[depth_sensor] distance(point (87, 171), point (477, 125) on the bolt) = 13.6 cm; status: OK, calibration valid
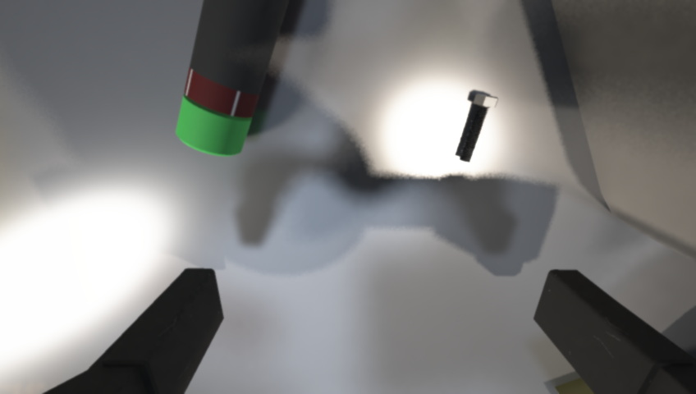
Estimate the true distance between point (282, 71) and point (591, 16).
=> around 8.3 cm
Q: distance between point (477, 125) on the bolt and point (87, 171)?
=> 13.6 cm
